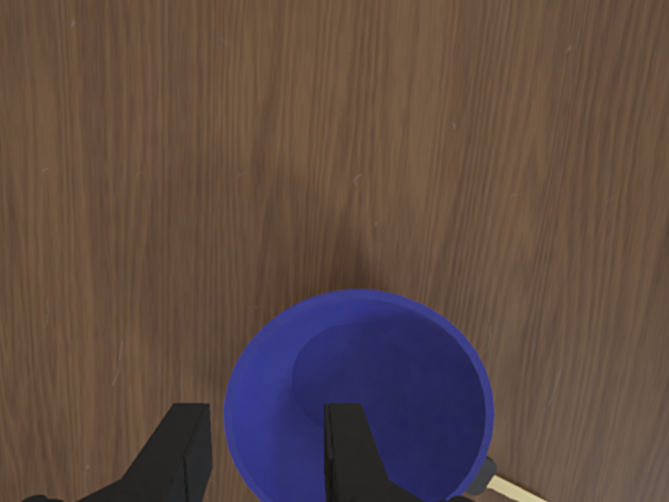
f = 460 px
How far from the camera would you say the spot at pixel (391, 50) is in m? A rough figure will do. 0.18 m
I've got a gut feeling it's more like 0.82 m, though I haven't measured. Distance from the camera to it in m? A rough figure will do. 0.18 m
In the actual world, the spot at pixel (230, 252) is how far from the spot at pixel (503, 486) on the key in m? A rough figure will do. 0.16 m
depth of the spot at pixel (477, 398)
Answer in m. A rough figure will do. 0.17 m
